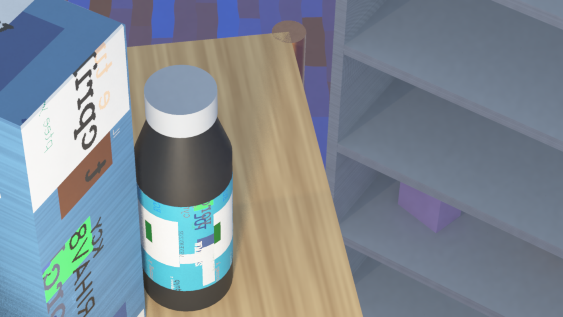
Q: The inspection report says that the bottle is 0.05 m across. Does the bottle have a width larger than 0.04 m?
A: yes
